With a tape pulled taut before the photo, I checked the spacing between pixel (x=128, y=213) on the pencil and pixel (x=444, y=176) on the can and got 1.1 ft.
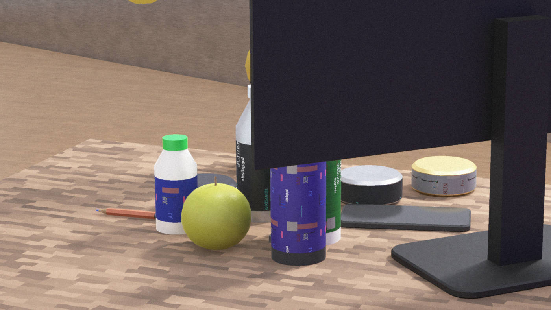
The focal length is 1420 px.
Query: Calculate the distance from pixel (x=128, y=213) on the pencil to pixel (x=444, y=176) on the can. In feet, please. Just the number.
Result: 1.1
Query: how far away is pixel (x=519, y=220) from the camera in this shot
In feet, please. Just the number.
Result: 4.2
